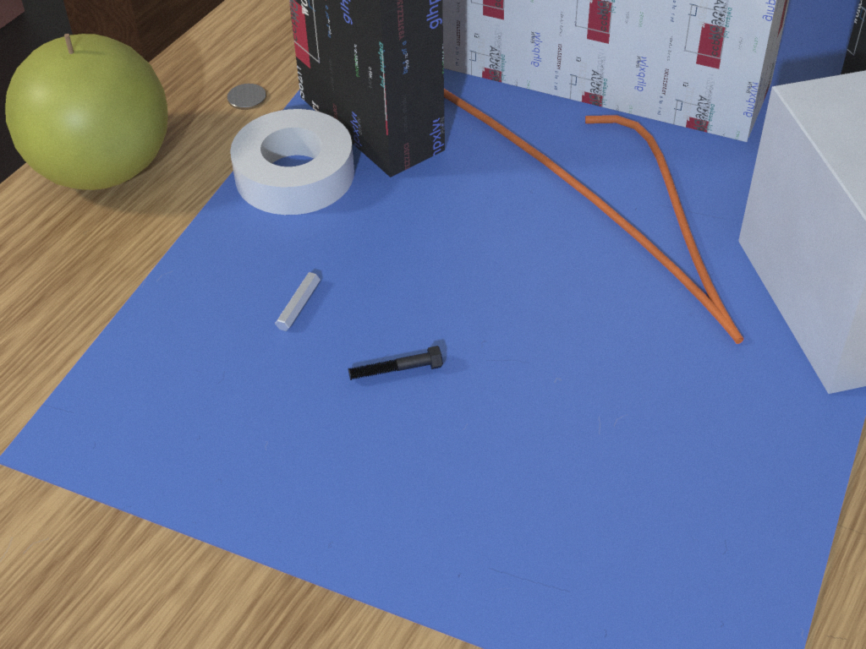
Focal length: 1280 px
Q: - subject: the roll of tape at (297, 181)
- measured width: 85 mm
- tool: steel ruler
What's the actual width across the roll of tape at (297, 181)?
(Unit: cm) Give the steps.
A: Physical size ≈ 8.5 cm, as given
There's nothing to calculate: the width is 8.5 cm.
